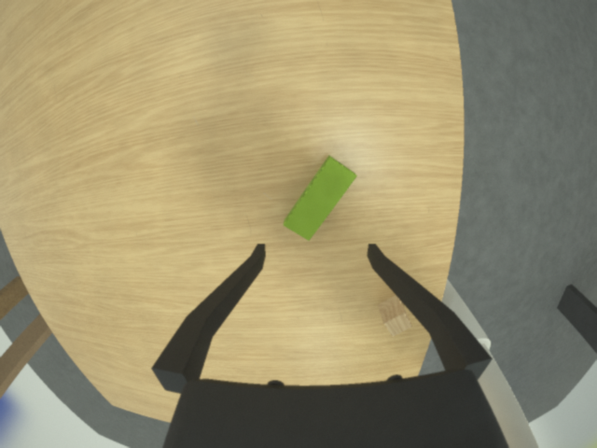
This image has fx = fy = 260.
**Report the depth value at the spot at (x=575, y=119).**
about 70.8 cm

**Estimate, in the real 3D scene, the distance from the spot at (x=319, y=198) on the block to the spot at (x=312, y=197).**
about 0.7 cm

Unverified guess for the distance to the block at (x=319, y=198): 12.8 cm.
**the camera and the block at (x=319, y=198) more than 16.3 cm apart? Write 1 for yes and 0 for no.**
1

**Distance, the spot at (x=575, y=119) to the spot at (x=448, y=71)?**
about 138.8 cm

